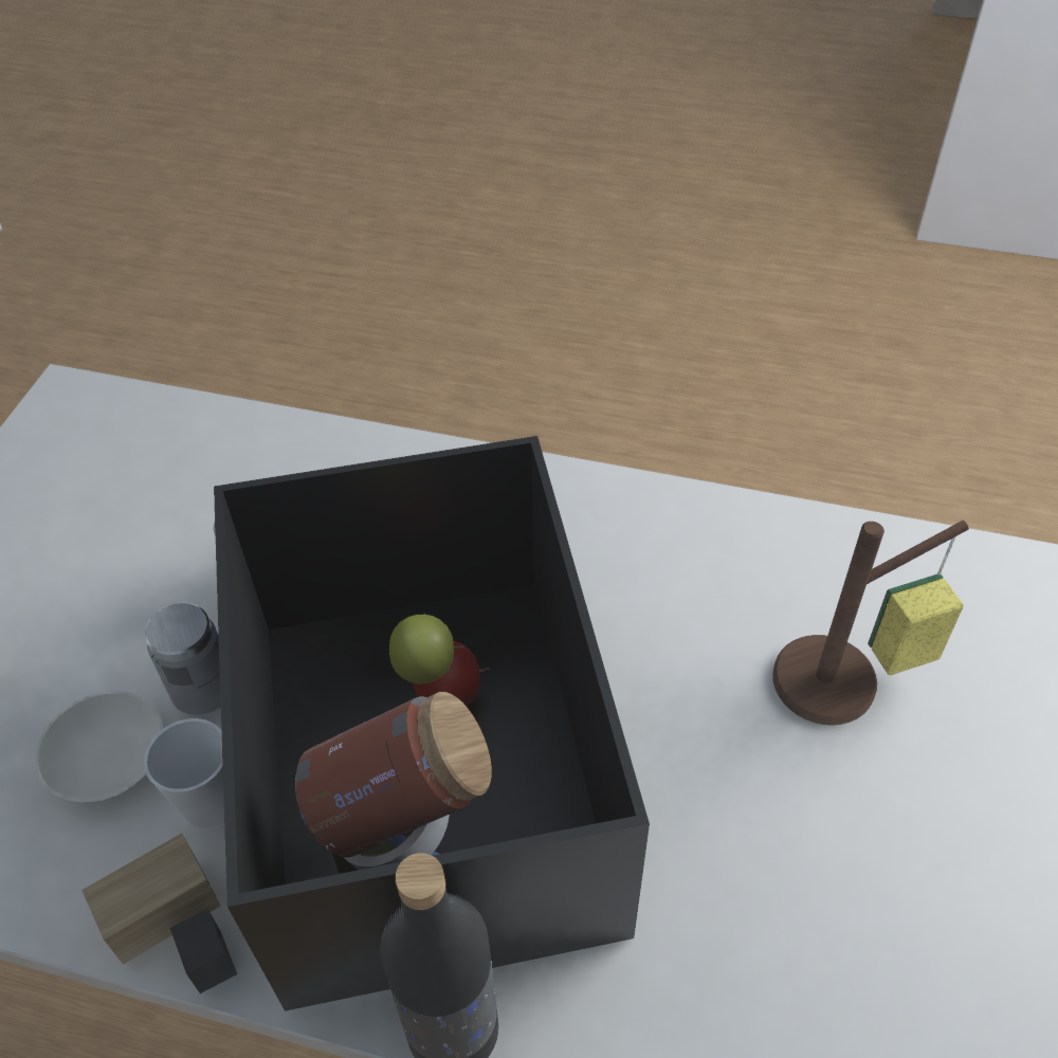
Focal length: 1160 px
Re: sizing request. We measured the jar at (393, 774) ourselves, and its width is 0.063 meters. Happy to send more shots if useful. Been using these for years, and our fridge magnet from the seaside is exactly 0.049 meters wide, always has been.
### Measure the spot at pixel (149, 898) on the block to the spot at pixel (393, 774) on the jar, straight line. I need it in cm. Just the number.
21

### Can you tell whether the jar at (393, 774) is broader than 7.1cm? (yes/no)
No

